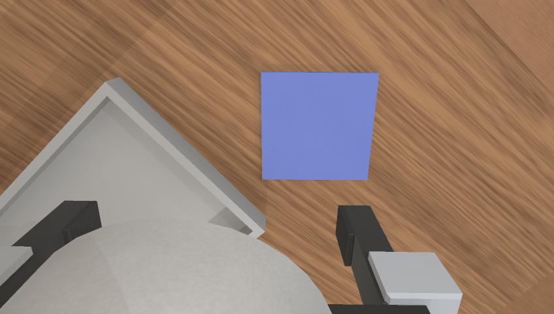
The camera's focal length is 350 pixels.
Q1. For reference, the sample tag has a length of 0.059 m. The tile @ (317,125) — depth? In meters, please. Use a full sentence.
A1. The z-distance from the camera to the tile @ (317,125) is 0.304 m.

